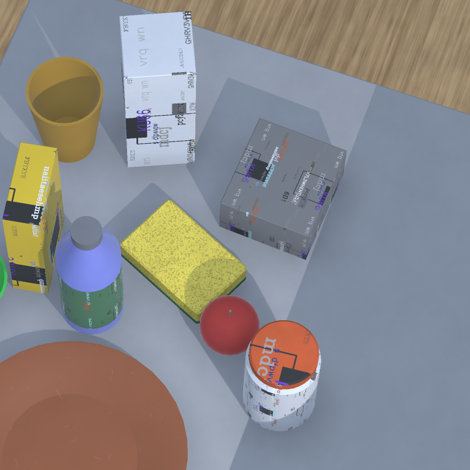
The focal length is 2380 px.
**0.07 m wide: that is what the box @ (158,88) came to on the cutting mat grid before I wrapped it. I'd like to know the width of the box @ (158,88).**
0.07 m

